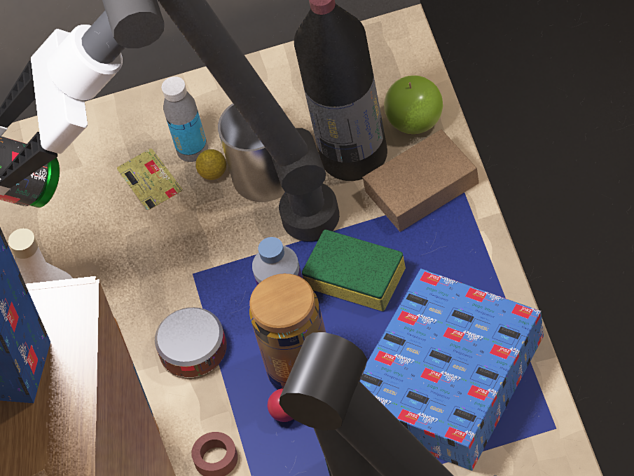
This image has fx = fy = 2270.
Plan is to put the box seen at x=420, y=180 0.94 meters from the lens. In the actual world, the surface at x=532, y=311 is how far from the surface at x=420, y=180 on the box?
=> 0.26 meters.
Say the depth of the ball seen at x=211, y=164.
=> 2.91 meters.
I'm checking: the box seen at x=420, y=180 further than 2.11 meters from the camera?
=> Yep.
